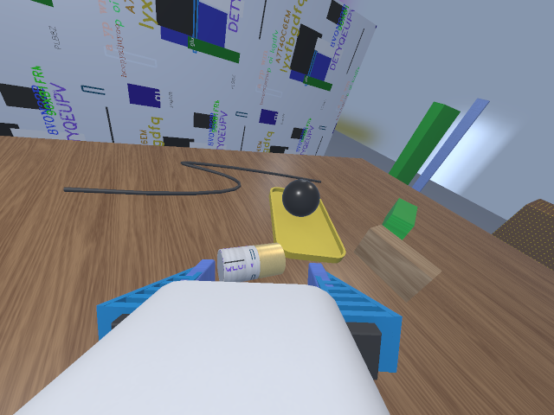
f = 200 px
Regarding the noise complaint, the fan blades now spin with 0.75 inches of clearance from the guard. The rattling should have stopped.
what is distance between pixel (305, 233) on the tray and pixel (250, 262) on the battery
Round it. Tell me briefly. Estimated: 5 inches.
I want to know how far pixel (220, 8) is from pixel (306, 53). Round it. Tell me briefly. Somewhere around 10 inches.
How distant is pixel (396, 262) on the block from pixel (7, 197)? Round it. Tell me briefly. Roughly 17 inches in a straight line.
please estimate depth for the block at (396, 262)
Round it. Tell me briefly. Estimated at 9 inches.
